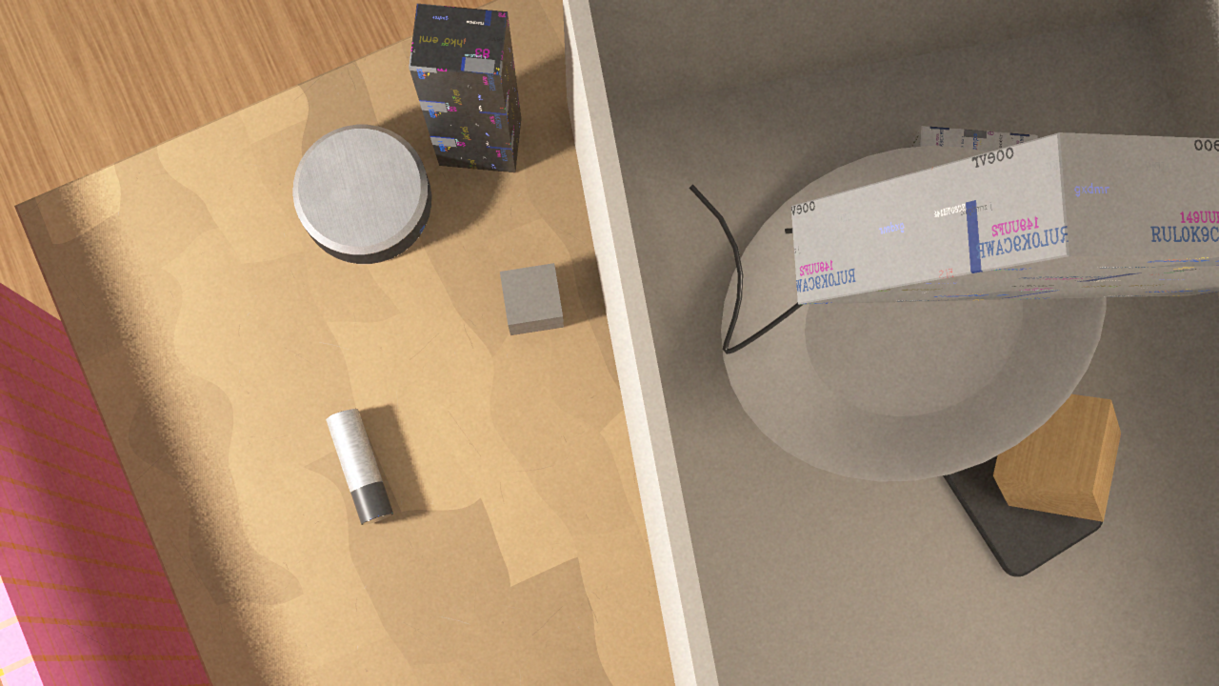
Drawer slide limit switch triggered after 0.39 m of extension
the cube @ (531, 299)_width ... 0.033 m
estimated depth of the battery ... 1.022 m
